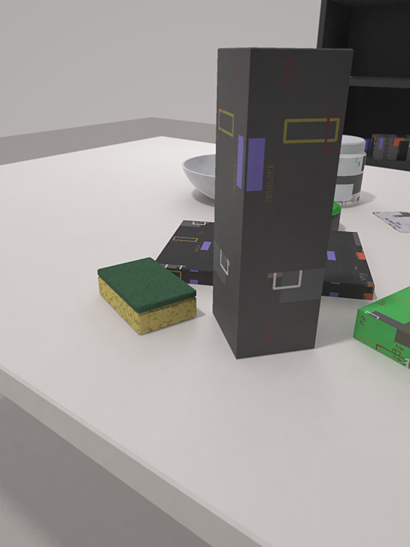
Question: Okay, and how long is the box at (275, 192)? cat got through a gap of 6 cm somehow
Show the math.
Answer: Depth ≈ 31.4 cm
Endpoints: (279, 352), (285, 48)
Size in pixels = √((285 - 279)² + (352 - 48)²) = 304 px
Focal length ≈ 470 px
Real size = depth · size in pixels / focal length = 31.4 · 304 / 470 = 20.3 cm
